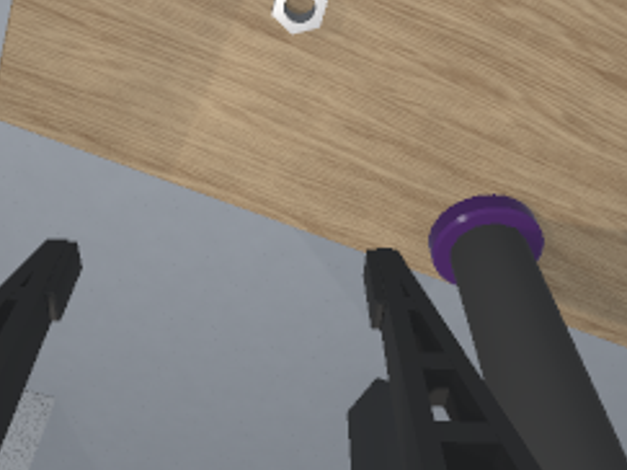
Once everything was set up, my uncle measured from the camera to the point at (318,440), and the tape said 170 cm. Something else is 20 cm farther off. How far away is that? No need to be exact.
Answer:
190 cm
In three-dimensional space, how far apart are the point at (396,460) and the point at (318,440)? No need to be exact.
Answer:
roughly 37 cm
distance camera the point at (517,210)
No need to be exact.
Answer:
roughly 39 cm
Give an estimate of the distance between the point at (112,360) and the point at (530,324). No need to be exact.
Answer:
roughly 132 cm
